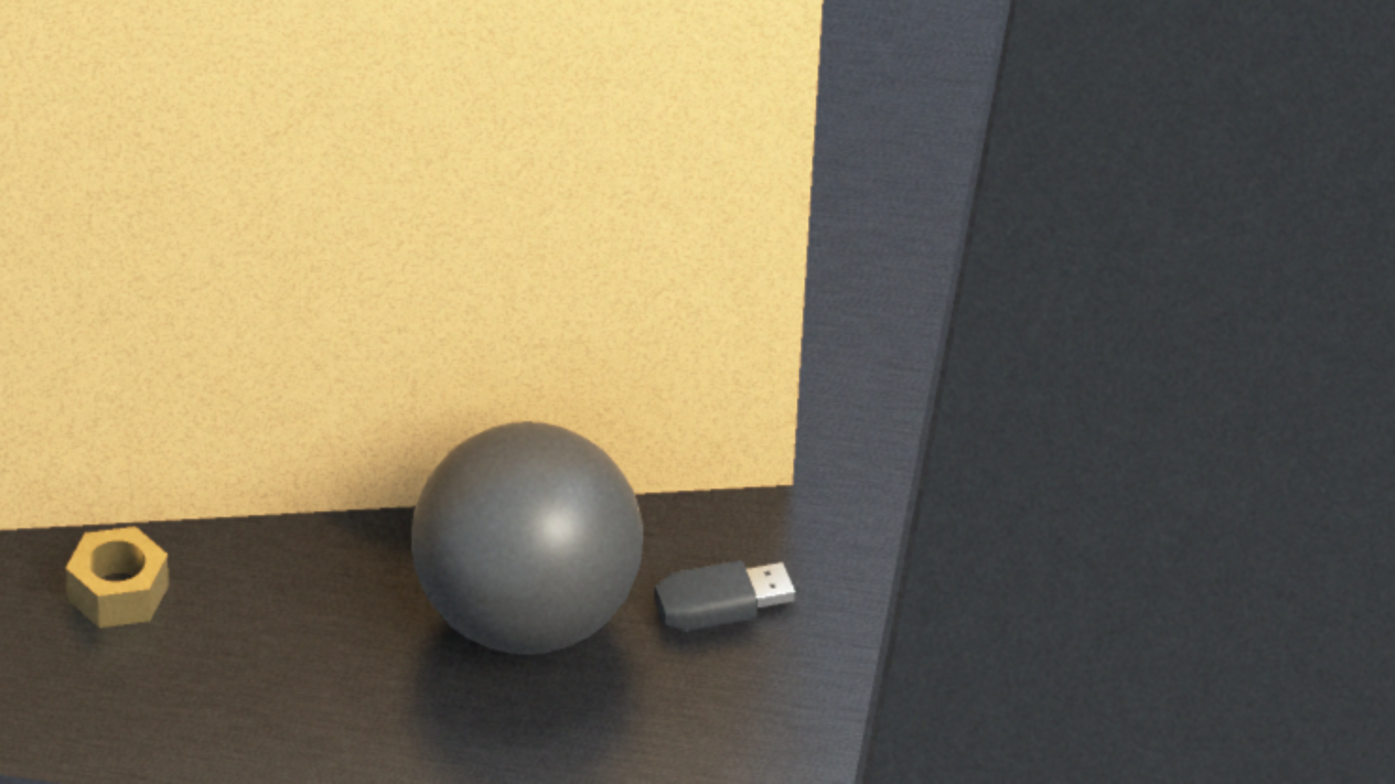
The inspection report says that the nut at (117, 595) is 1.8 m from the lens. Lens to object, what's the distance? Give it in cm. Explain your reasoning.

Distance ≈ 180.0 cm, as given
So the depth is 180.0 cm.
